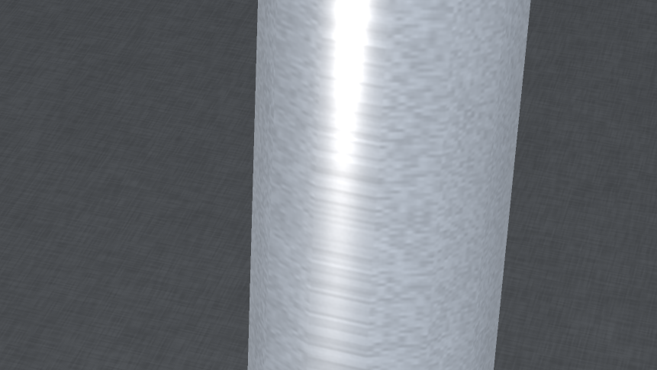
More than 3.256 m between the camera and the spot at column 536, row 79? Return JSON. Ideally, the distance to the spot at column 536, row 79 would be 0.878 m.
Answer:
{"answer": false}
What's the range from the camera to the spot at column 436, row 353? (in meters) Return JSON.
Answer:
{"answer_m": 0.332}
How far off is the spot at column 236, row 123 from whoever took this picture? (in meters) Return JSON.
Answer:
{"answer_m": 2.201}
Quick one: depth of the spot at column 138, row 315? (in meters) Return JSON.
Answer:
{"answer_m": 1.938}
